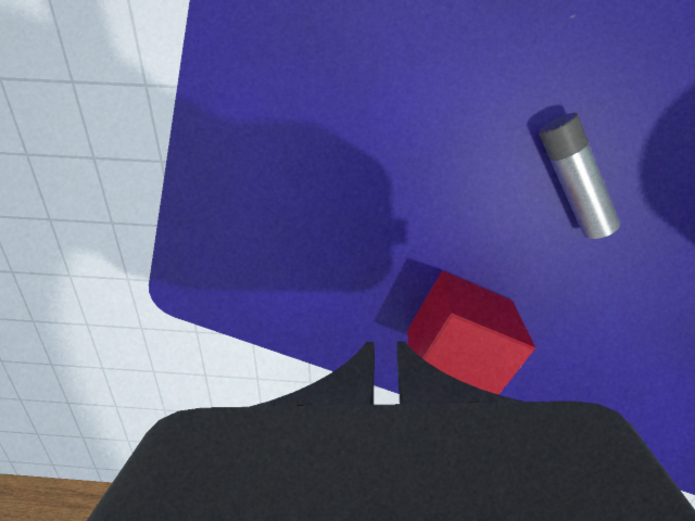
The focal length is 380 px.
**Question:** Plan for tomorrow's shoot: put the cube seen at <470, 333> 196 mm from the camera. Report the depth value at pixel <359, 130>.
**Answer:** Depth: 156 mm.

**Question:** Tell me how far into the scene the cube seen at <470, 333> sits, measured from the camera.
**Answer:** Roughly 146 mm.

